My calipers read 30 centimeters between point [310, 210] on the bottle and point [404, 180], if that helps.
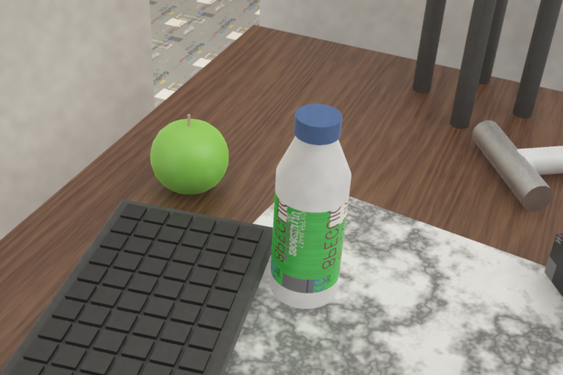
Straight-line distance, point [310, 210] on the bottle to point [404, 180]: 30 centimeters.
